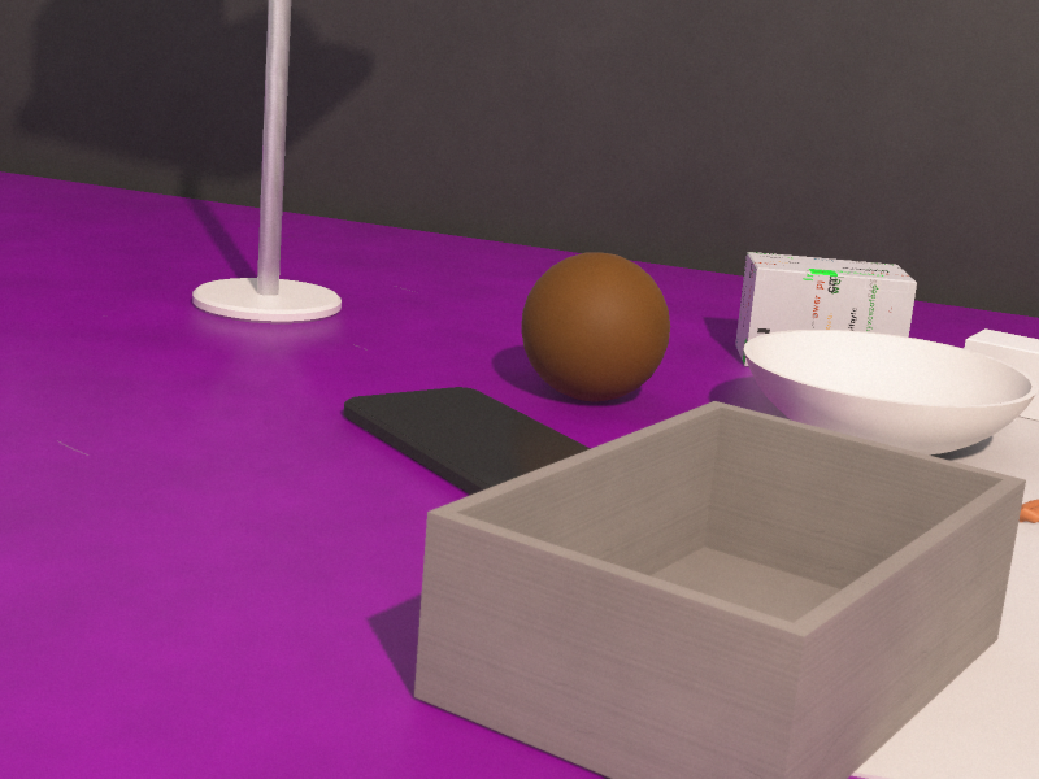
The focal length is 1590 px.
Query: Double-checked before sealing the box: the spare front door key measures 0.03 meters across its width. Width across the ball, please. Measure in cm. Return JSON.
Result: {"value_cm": 7.1}
